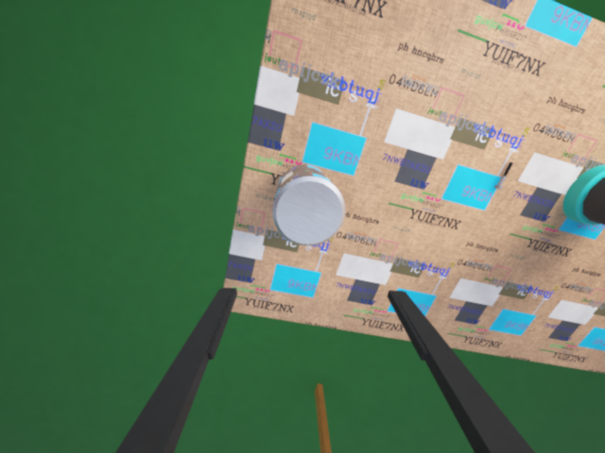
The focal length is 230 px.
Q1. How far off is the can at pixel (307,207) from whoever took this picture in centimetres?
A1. About 22.5 centimetres.

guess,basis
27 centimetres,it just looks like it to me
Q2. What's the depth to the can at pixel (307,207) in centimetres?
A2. About 22.5 centimetres.

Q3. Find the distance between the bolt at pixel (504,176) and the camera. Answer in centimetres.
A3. About 33.2 centimetres.

